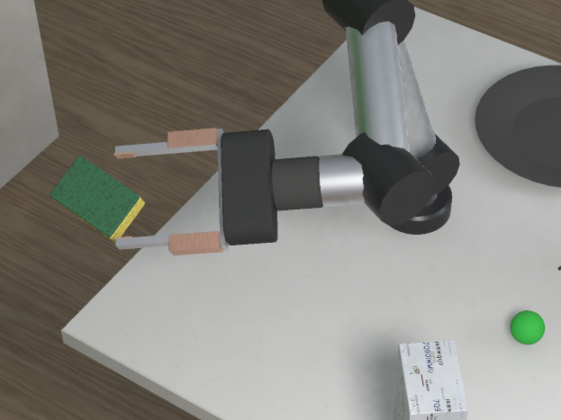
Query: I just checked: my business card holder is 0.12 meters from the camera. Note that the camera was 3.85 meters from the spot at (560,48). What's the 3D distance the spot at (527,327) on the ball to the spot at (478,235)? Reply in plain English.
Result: I get 0.23 meters.
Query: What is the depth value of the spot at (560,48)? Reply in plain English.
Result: I'll go with the given 3.85 meters.
